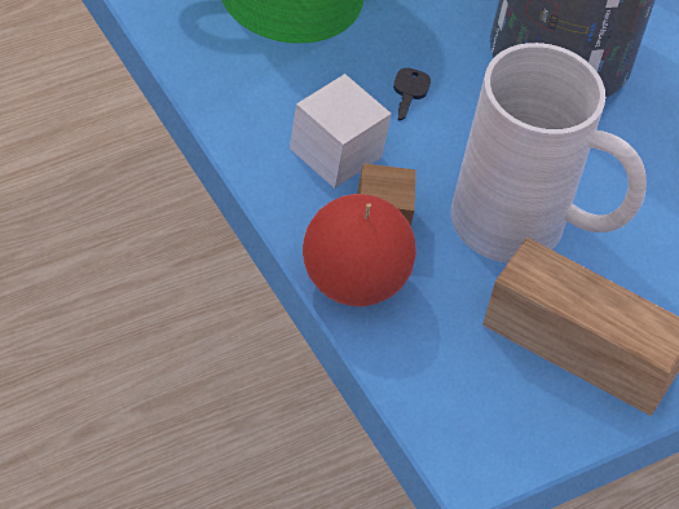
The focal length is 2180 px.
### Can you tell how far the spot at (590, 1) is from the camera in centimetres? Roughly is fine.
122 cm

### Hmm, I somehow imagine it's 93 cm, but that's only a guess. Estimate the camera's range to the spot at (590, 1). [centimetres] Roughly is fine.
122 cm

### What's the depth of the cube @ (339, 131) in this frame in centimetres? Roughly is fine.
121 cm

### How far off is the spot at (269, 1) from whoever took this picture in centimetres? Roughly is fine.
127 cm

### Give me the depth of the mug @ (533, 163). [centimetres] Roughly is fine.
115 cm

